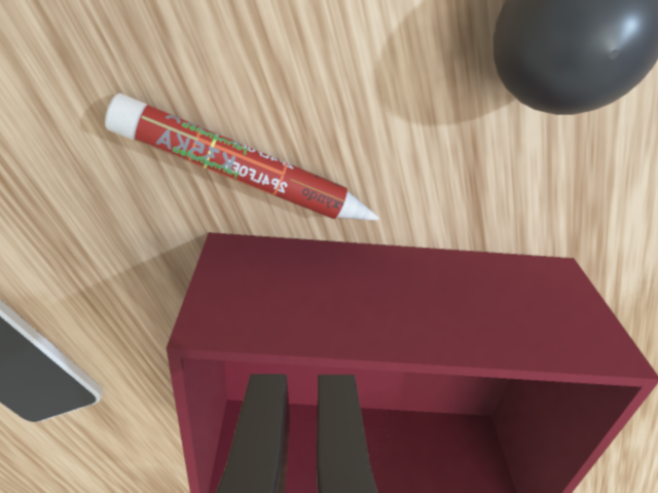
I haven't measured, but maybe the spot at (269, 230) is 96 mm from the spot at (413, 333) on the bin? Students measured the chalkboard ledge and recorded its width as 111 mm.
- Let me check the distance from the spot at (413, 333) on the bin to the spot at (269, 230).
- Approx. 91 mm
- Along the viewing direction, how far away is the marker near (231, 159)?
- Approx. 199 mm
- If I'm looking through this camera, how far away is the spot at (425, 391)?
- Approx. 310 mm
